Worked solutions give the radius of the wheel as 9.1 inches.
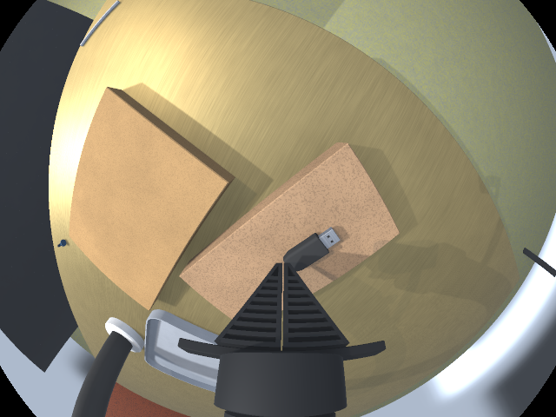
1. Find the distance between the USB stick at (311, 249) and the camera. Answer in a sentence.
The z-distance from the camera to the USB stick at (311, 249) is 5.6 inches.
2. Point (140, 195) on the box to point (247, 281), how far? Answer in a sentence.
Measured point to point, point (140, 195) on the box and point (247, 281) are 4.8 inches apart.
